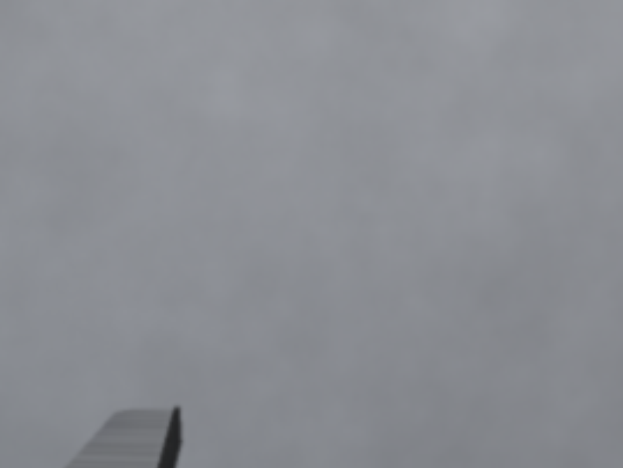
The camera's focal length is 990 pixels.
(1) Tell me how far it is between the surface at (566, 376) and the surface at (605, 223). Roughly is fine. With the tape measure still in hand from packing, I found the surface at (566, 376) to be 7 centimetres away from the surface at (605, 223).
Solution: 7 centimetres.
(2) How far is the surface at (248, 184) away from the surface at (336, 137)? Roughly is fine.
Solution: Around 4 centimetres.
